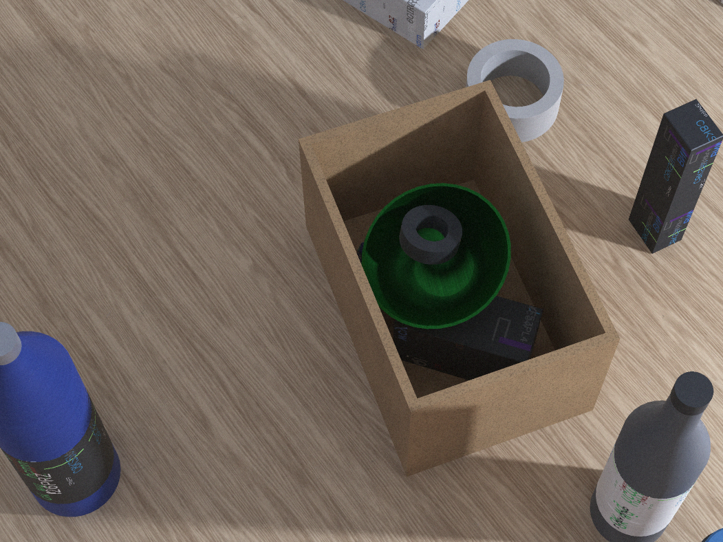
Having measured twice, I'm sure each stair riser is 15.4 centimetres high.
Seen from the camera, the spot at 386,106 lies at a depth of 153.1 centimetres.
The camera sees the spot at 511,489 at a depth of 132.2 centimetres.
